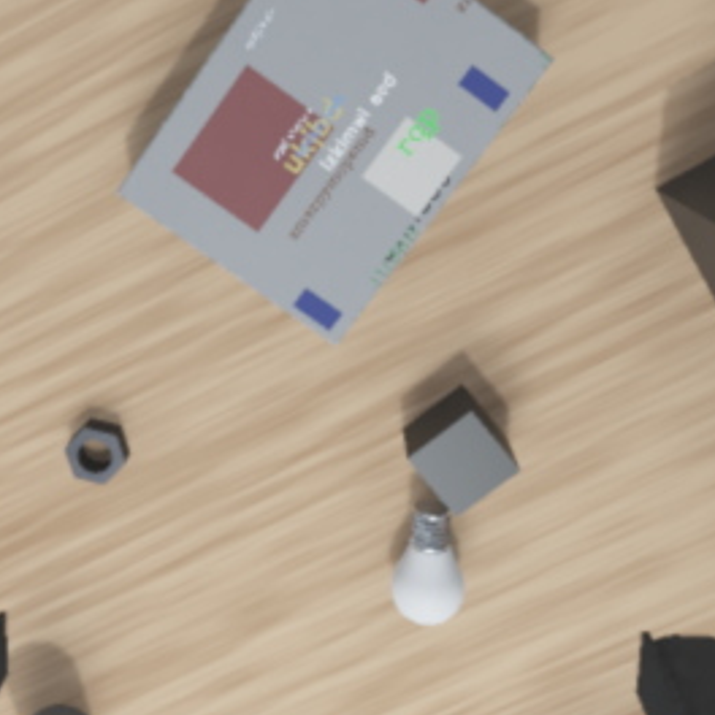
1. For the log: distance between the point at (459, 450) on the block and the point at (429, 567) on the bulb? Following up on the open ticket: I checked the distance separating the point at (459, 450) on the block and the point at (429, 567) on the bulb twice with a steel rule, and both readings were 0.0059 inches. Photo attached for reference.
It looks closer to 1.8 inches, so I'd double-check that 0.0059 inches.
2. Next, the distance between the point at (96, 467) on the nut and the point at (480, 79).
Around 7.5 inches.
